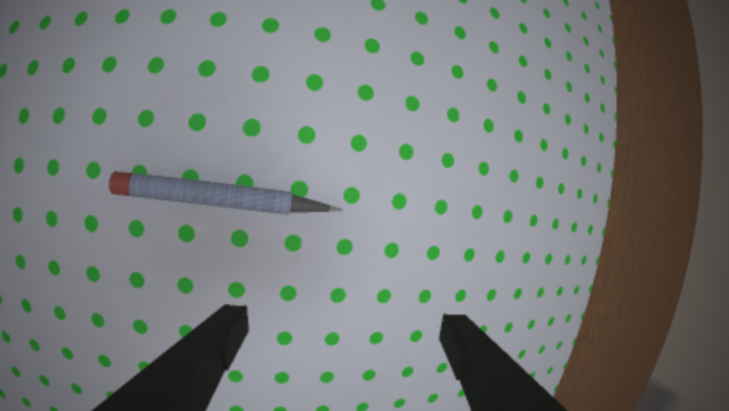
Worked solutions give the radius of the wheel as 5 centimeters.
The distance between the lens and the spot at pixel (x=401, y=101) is 21 centimeters.
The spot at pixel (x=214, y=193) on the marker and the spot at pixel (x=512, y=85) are 23 centimeters apart.
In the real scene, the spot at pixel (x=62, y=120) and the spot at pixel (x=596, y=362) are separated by 293 centimeters, point to point.
